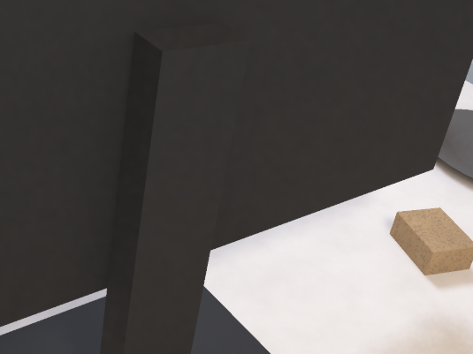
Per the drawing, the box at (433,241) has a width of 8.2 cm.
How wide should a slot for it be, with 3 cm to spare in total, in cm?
11.2 cm.

